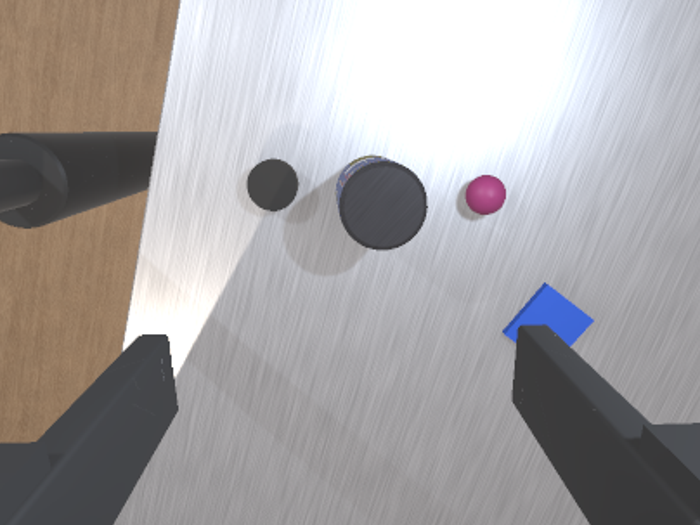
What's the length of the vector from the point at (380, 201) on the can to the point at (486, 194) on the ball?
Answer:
Measured in 3D, the distance from the point at (380, 201) on the can to the point at (486, 194) on the ball is 13.2 cm.
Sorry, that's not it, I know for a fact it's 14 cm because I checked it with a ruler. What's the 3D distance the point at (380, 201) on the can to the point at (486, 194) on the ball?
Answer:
In the real scene, the point at (380, 201) on the can and the point at (486, 194) on the ball are separated by 14 cm, point to point.
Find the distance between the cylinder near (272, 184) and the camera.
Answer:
The distance between the lens and the cylinder near (272, 184) is 52.8 cm.
